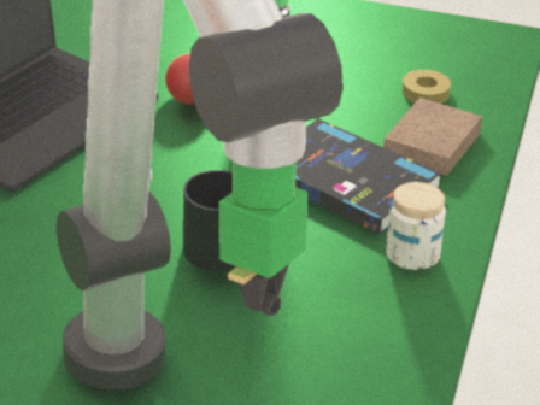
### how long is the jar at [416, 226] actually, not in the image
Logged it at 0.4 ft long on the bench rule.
0.4 ft

